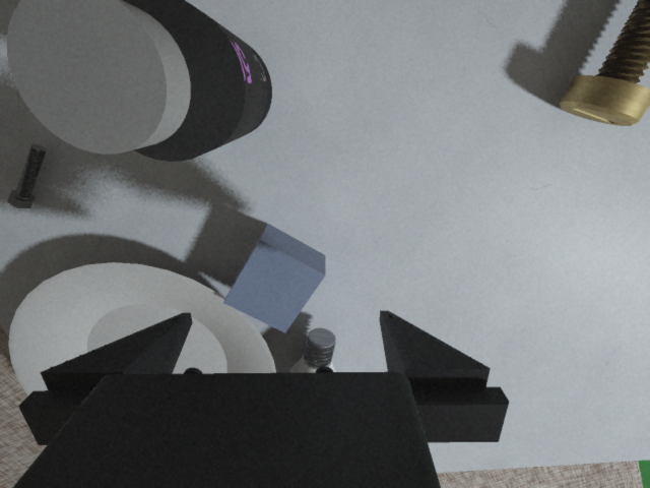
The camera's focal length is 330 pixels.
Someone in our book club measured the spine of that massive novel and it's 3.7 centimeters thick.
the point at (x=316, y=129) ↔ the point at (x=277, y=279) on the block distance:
7.7 centimeters.
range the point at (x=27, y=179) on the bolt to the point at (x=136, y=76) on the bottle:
15 centimeters.
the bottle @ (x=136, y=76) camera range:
6.5 centimeters.
